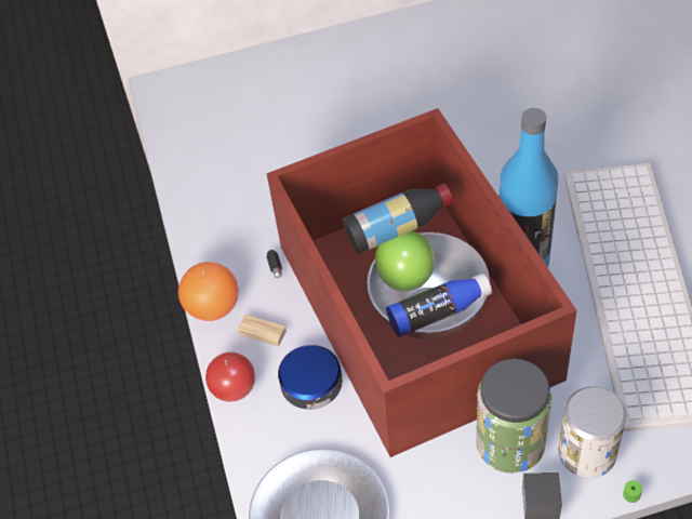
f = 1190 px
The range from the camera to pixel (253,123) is 6 feet.
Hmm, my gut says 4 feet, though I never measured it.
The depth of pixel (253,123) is 6 feet.
